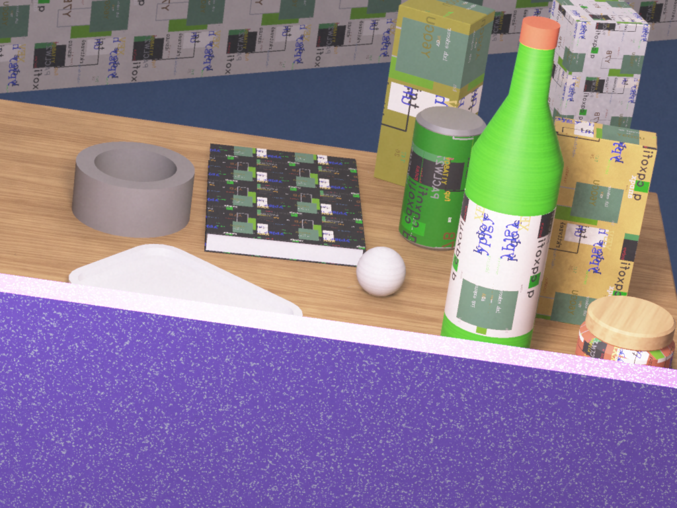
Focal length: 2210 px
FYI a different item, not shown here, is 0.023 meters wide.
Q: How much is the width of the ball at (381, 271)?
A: roughly 0.04 meters
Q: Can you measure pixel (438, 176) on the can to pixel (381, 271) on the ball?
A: roughly 0.14 meters
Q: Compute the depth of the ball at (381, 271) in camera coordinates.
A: roughly 1.93 meters
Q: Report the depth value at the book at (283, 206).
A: roughly 2.06 meters
